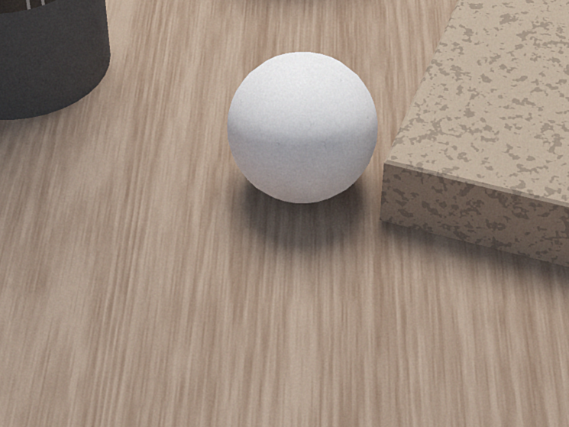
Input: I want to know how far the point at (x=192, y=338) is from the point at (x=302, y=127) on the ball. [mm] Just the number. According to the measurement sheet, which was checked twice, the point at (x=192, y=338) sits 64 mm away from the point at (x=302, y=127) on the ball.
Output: 64
